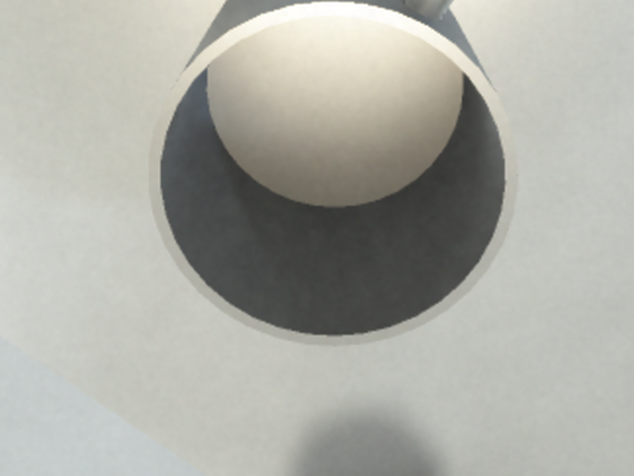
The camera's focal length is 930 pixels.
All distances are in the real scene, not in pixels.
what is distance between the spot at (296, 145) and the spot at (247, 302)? It's about 3.1 in.
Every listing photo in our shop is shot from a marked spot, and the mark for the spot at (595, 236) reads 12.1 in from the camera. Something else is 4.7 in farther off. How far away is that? That would be 16.8 in.
